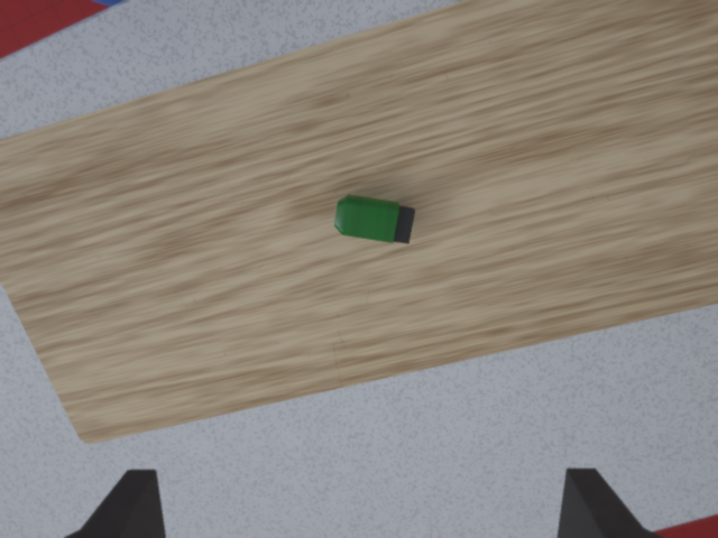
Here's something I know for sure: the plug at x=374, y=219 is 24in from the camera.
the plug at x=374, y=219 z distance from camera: 24in
